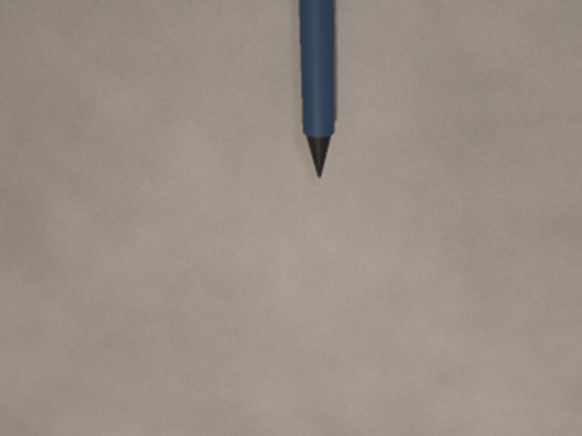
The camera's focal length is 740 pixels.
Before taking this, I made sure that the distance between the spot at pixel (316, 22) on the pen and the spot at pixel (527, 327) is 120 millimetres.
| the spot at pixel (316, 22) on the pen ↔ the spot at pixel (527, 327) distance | 120 millimetres |
